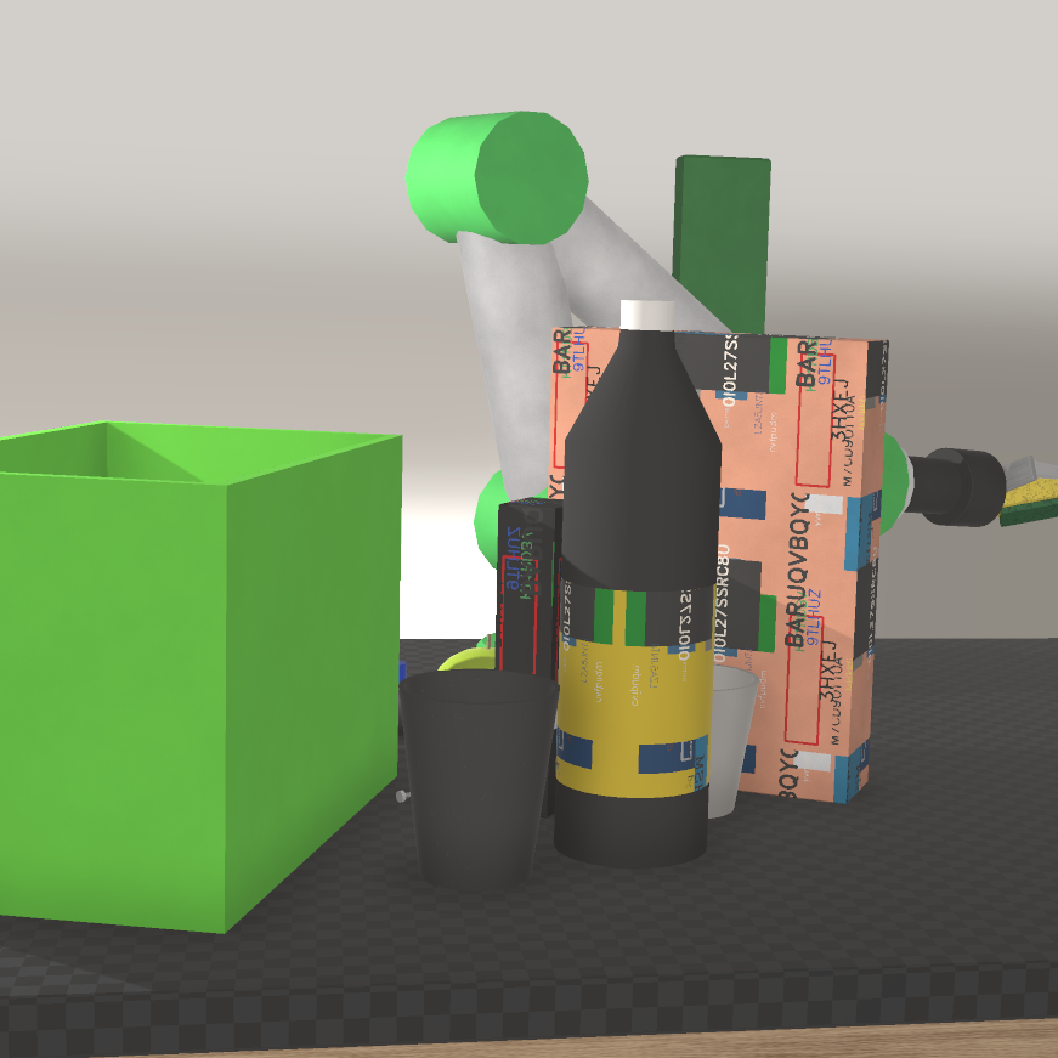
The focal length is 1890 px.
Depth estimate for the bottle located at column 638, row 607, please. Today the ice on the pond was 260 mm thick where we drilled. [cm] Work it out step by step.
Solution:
Actual size: about 31.2 cm
Endpoints: (631, 868), (647, 301)
Apparent size = sqrt((647 - 631)^2 + (868 - 301)^2) = 567 px
Distance from the camera = focal length * actual size / apparent size = 1890 * 31.2 / 567 = 104.0 cm
